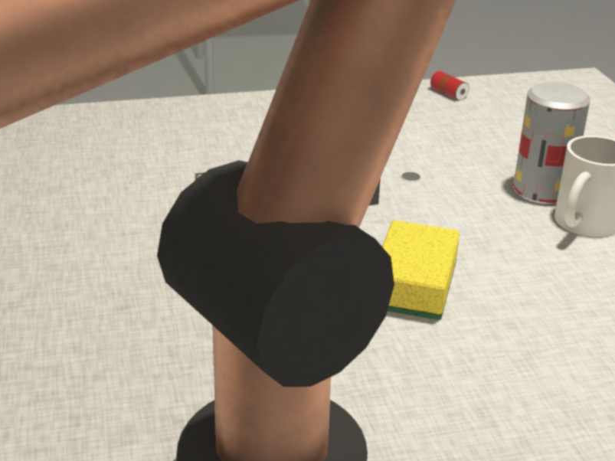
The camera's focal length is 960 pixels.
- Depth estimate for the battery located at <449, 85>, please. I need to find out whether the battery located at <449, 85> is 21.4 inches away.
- 51.2 inches
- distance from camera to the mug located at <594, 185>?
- 38.7 inches
